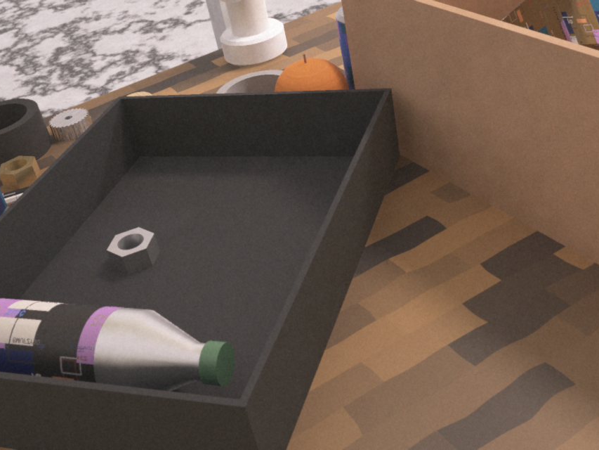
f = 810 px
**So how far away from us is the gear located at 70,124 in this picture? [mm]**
970mm or so.

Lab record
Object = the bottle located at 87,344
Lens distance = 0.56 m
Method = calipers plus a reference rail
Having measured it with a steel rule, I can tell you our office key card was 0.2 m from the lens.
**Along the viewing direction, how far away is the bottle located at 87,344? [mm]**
It's 560mm.

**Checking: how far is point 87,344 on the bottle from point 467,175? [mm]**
It comes to 367mm.

